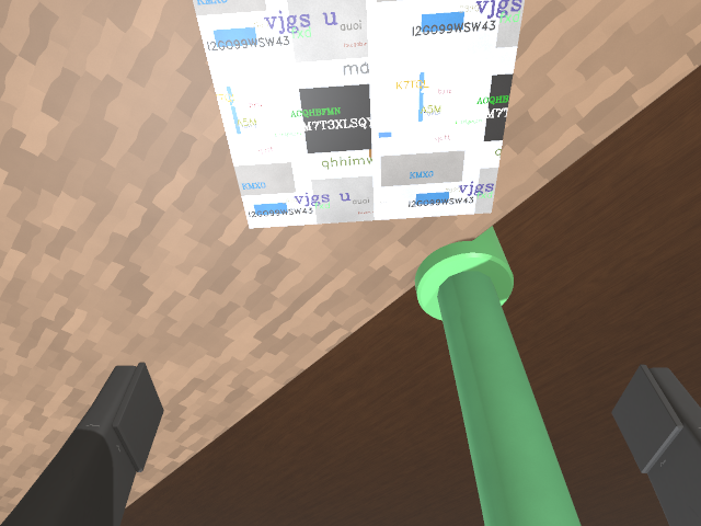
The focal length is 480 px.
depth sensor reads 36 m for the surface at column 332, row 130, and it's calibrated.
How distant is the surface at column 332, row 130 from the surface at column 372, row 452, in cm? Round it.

198 cm

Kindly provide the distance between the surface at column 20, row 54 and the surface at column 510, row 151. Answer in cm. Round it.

35 cm

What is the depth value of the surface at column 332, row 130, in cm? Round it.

36 m can't be right. It looks like about 36 cm.

